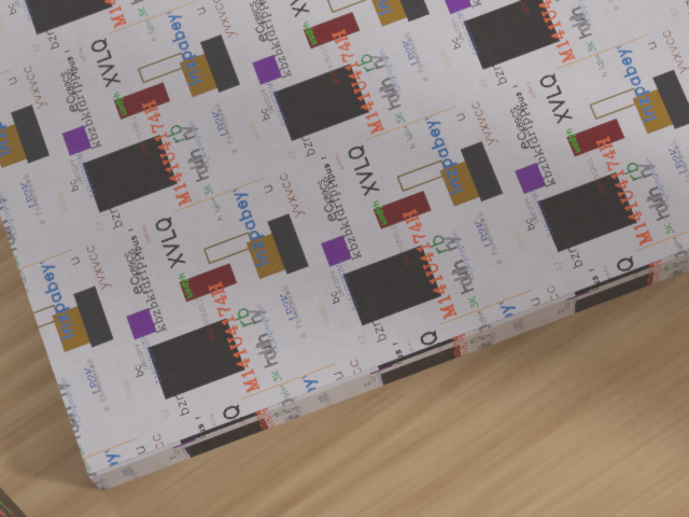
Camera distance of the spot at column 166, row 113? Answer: The z-distance from the camera to the spot at column 166, row 113 is 0.72 m.
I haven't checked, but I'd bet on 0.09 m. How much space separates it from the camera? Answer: The depth of the spot at column 166, row 113 is 0.72 m.
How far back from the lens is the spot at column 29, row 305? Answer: Measured from the camera, the spot at column 29, row 305 is 0.73 m away.
